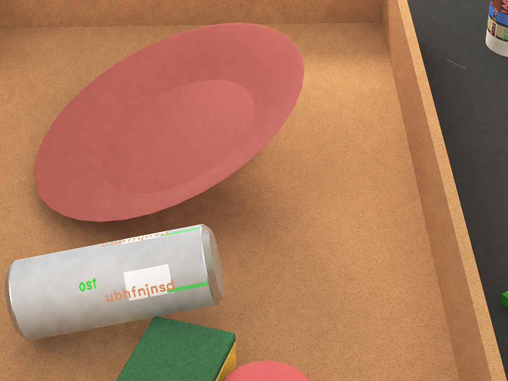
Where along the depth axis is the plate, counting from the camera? Approx. 0.944 m
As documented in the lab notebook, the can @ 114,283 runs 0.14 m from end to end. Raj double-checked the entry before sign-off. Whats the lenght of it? 0.14 m
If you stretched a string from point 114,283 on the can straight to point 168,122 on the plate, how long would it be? Approx. 0.237 m
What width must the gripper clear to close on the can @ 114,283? Approx. 0.053 m
